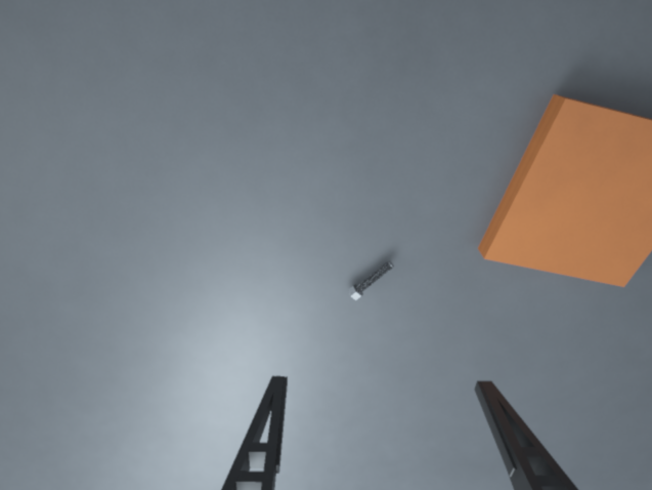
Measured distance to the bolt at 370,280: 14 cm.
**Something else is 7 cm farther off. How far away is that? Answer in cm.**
21

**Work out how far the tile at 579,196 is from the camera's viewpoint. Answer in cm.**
11.9

